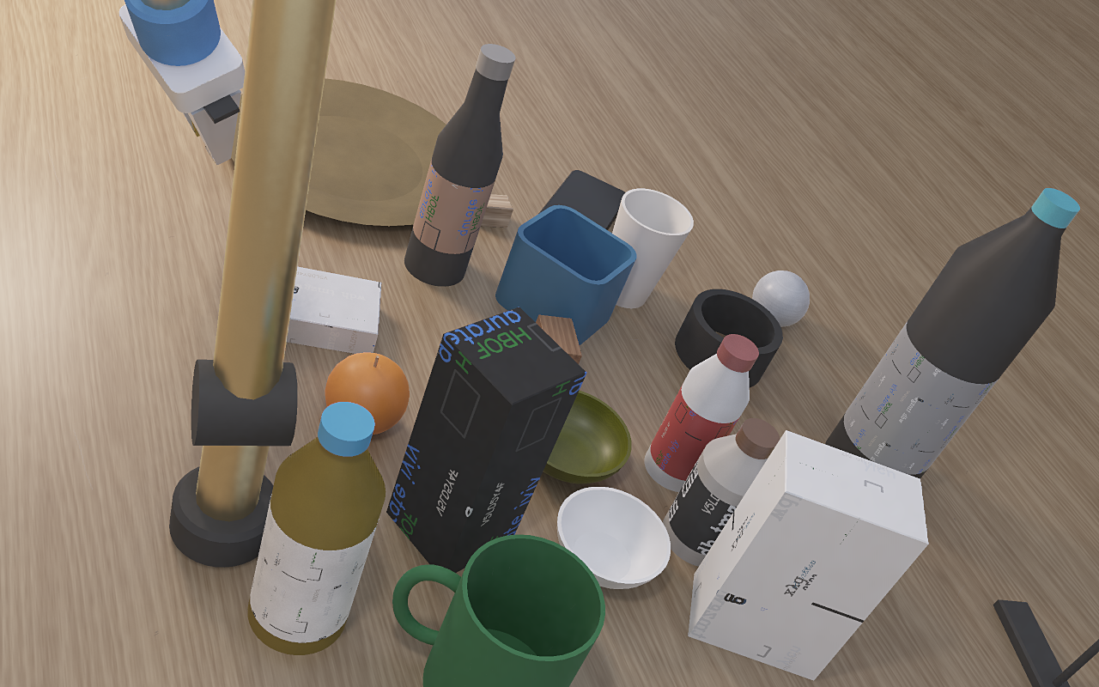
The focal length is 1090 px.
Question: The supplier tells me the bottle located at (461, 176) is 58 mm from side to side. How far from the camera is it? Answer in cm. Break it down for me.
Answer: True size ≈ 5.8 cm (given)
Opposite edges: (433, 155), (496, 174)
Size in pixels = √((496 − 433)² + (174 − 155)²) = 66 px
Depth = focal length × true size ÷ size in pixels = 1090 × 5.8 ÷ 66 = 95.8 cm
